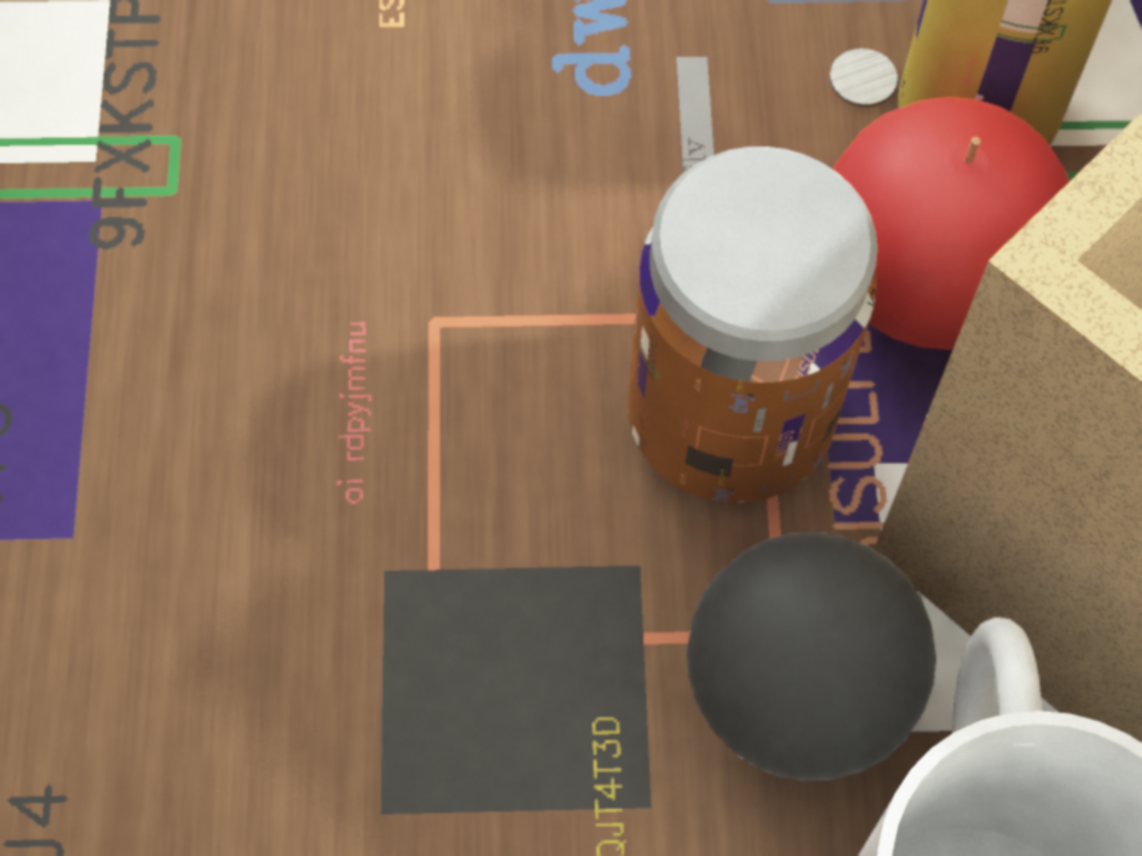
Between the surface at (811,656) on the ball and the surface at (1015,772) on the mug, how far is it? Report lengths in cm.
5.8 cm

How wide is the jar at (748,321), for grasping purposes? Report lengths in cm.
6 cm

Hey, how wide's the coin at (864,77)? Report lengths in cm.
2.2 cm

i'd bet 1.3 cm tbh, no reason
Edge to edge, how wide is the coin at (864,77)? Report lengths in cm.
2.2 cm

